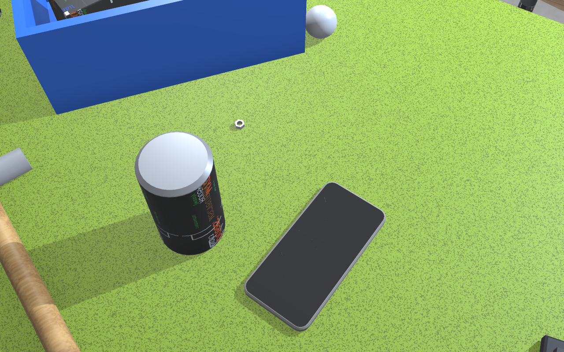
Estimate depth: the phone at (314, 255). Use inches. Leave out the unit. 22.5
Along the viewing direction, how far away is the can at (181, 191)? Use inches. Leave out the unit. 18.9
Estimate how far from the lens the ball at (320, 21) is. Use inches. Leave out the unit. 27.7
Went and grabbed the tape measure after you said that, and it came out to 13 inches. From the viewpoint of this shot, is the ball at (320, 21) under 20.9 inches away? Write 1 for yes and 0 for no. 1
